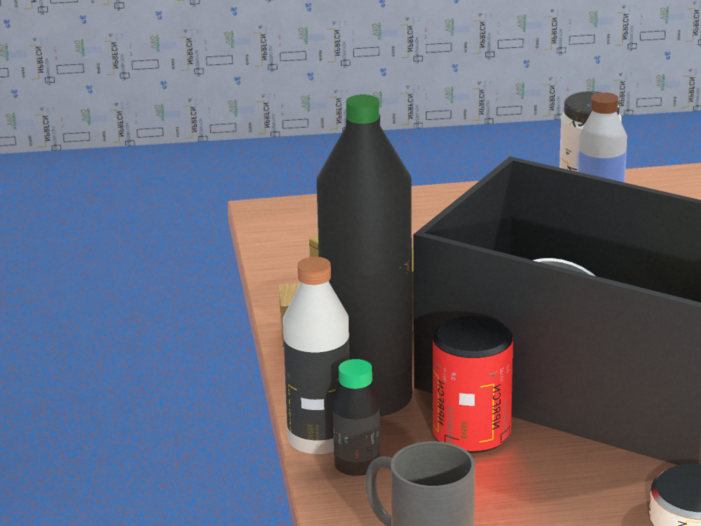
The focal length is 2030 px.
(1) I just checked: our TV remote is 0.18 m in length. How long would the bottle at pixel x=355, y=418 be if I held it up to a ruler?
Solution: Around 0.11 m, longest side.
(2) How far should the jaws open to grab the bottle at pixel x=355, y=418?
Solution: 0.04 m, roughly.
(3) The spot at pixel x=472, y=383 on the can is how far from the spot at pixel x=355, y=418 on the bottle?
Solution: Around 0.11 m.
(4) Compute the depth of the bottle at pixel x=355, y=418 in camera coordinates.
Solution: It's roughly 1.83 m from the lens.
